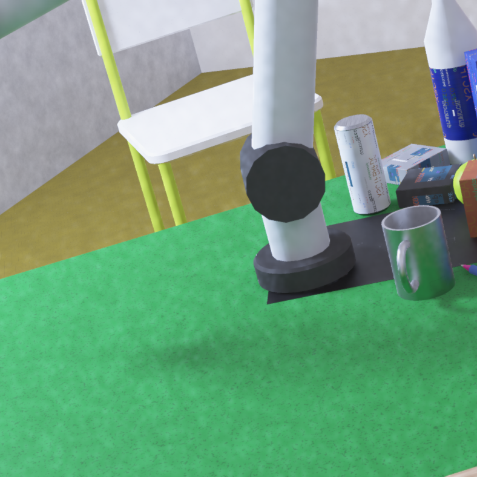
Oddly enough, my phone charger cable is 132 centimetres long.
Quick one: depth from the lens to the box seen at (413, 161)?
In camera coordinates, the box seen at (413, 161) has a depth of 191 centimetres.
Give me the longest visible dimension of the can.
The span of the can along its longest direction is 14 centimetres.
